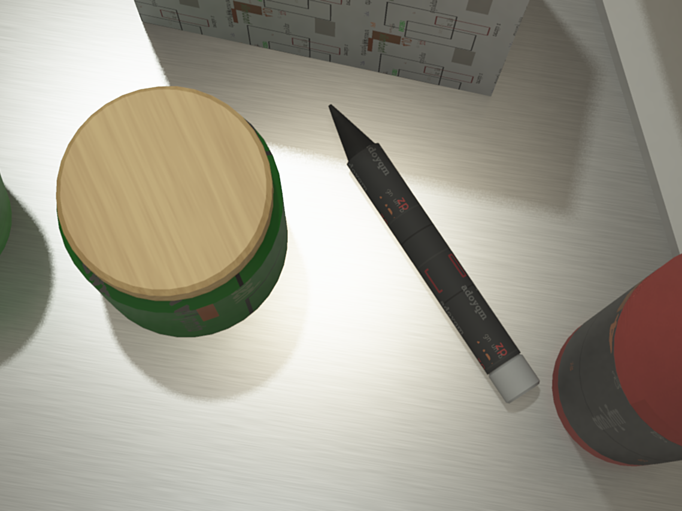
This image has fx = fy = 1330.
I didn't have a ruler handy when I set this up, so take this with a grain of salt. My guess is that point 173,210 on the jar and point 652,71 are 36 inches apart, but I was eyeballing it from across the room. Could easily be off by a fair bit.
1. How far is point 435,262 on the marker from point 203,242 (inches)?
4.7 inches
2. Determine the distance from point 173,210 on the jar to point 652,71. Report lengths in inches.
8.9 inches
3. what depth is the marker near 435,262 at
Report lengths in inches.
21.7 inches
